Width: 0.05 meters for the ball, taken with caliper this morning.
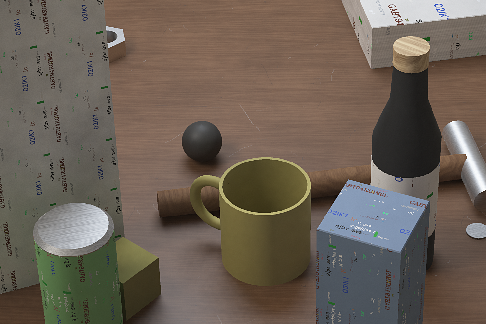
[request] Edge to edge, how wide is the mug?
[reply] About 0.11 meters.
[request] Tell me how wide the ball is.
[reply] 0.05 meters.
